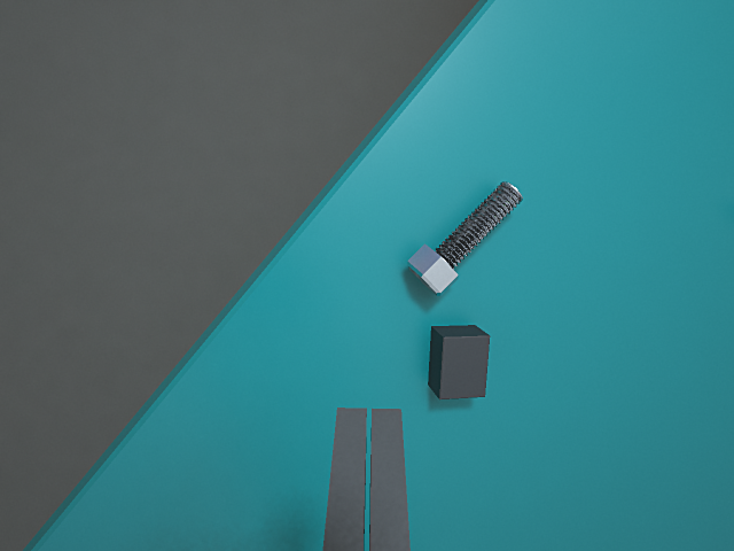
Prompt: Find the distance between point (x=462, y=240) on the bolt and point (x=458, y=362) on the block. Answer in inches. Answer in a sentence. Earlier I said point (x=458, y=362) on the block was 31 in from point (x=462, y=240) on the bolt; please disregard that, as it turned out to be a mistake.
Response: Measured point to point, point (x=462, y=240) on the bolt and point (x=458, y=362) on the block are 2 in apart.

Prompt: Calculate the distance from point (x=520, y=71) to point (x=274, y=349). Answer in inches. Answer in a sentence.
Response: A string stretched from point (x=520, y=71) to point (x=274, y=349) would measure 6.1 in.

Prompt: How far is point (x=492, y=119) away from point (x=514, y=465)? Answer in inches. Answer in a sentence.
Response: Measured point to point, point (x=492, y=119) and point (x=514, y=465) are 6.4 in apart.

